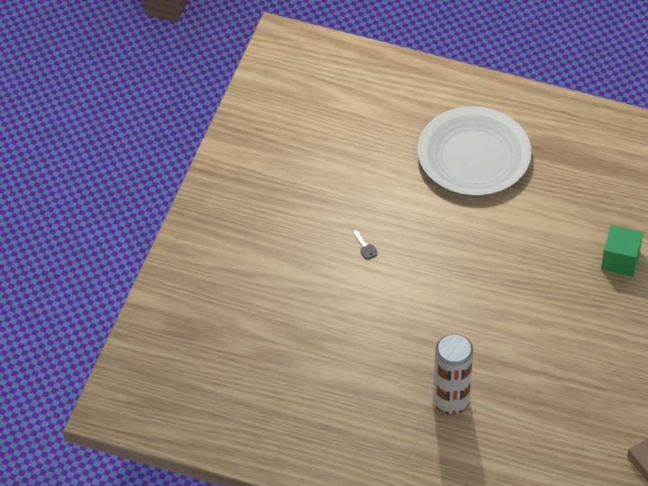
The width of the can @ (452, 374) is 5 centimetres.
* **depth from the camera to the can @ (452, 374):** 320 centimetres
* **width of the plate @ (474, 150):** 17 centimetres
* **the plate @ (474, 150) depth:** 356 centimetres
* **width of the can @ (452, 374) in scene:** 5 centimetres
